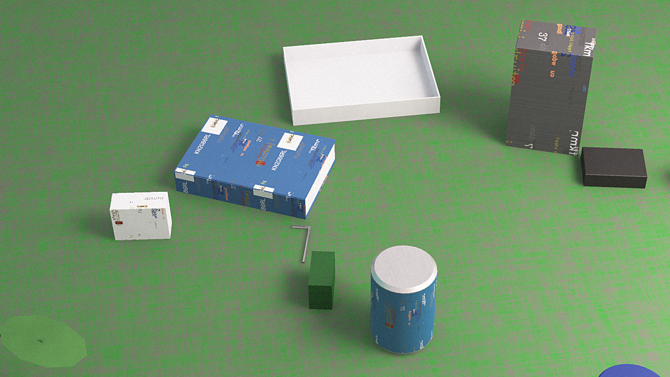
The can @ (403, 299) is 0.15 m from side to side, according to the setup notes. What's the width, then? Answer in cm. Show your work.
True span = 15.0 cm (your figure)
No estimate is needed, so the answer is 15.0 cm.
